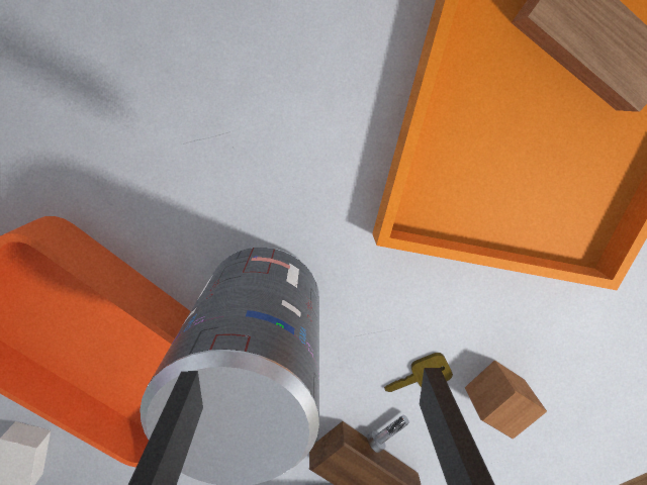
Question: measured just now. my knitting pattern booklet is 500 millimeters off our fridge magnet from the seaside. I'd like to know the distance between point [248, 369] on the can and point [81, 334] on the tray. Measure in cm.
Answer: roughly 18.7 centimetres

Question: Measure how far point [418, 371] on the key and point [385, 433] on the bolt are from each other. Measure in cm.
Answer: roughly 6 centimetres

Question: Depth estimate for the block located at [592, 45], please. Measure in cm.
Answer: roughly 18 centimetres

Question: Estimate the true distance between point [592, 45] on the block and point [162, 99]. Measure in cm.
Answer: roughly 22.2 centimetres

